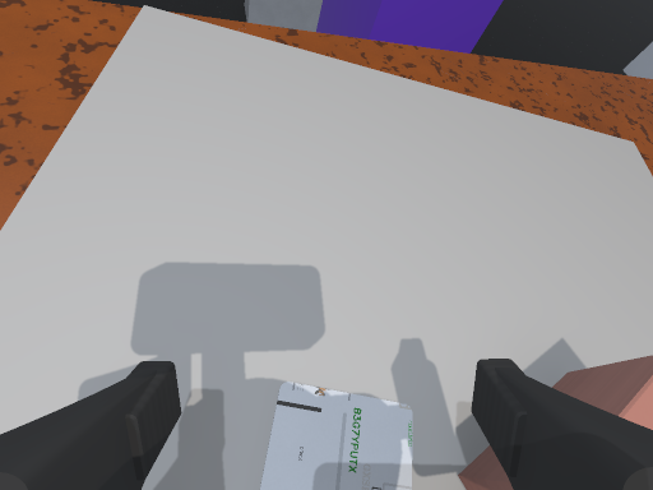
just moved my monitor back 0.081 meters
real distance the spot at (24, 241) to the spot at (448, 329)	0.18 meters.
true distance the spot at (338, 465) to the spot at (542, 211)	0.191 meters.
